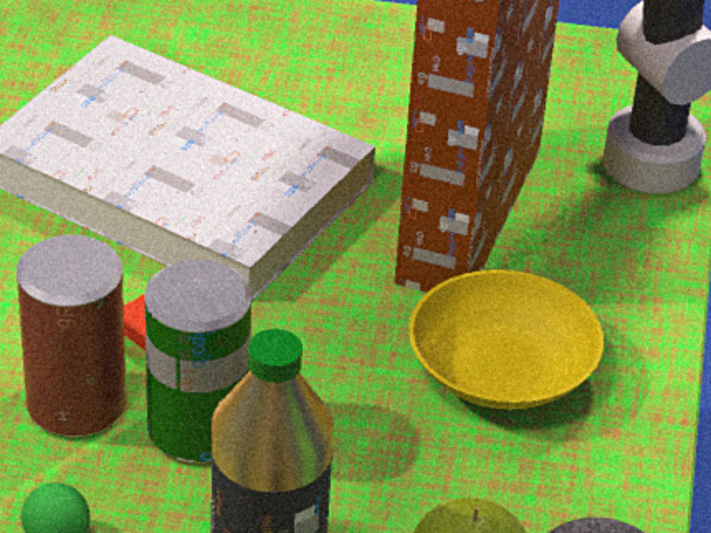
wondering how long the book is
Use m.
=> About 0.24 m
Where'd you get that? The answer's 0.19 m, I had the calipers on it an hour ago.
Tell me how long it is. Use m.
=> 0.19 m
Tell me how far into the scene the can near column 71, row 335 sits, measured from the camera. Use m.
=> About 1.16 m
